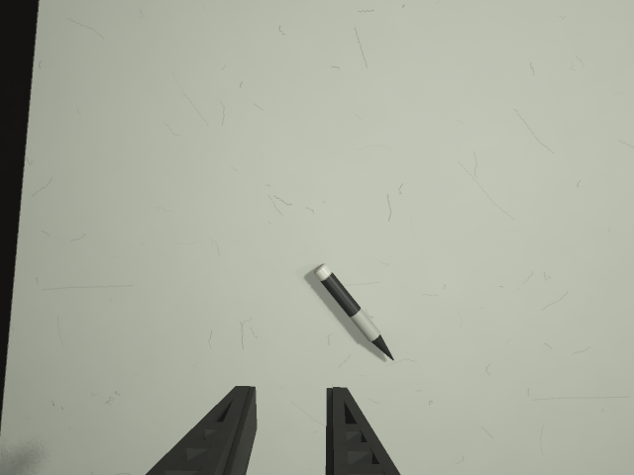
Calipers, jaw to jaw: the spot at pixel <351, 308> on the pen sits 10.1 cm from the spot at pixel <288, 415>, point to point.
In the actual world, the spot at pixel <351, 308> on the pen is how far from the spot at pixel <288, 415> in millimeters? 101 millimeters
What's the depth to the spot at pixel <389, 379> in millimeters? 340 millimeters
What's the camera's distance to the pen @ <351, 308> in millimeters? 320 millimeters
